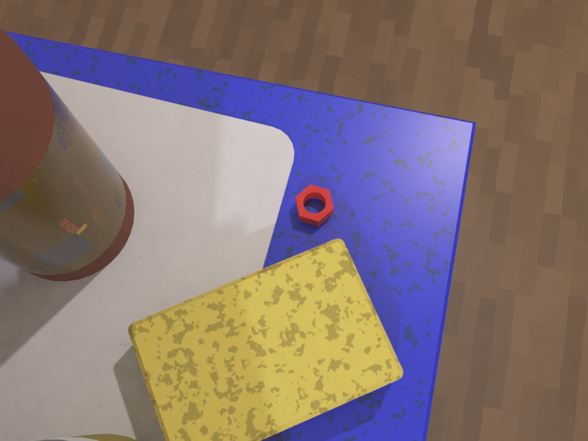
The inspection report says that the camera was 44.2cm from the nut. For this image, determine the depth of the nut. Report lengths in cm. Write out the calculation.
Distance = 44.2 cm (given)
No estimate is needed, so the answer is 44.2 cm.
